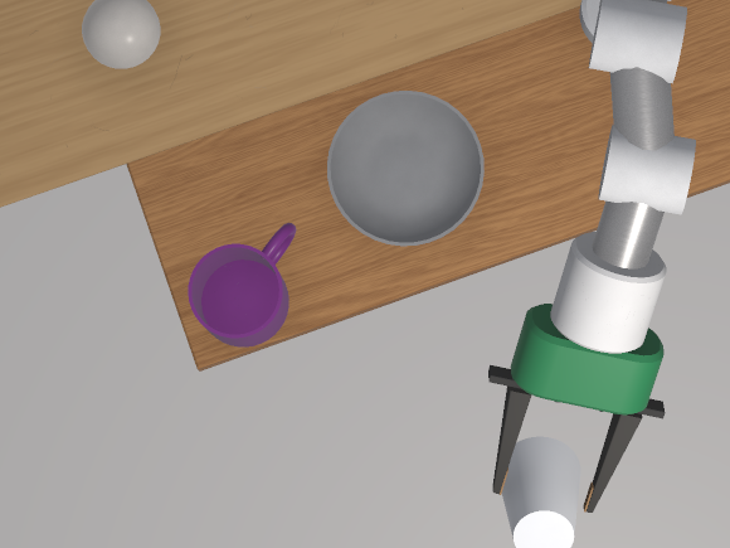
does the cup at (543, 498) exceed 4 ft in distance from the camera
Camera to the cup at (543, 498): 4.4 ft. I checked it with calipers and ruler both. Yes
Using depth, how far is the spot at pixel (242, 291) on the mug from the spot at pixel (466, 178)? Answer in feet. It comes to 0.5 ft.
